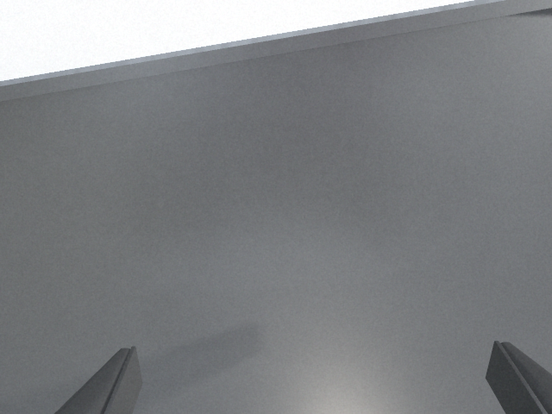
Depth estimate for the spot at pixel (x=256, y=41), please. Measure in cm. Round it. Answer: 11 cm.
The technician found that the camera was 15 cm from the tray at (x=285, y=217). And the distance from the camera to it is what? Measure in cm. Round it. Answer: 15 cm.
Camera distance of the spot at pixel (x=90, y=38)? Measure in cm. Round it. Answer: 13 cm.
